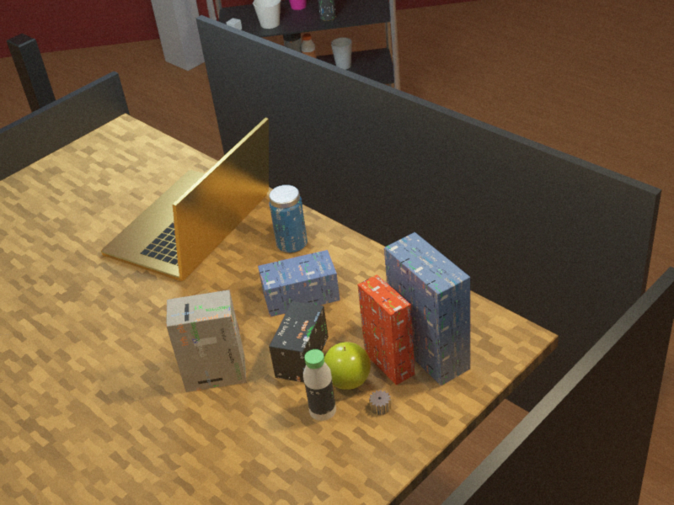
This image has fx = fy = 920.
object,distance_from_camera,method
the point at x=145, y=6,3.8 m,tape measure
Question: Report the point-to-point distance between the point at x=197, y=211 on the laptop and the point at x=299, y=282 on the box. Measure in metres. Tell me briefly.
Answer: It comes to 0.24 m.

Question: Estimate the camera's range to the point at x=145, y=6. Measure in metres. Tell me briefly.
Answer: That's 3.8 m.

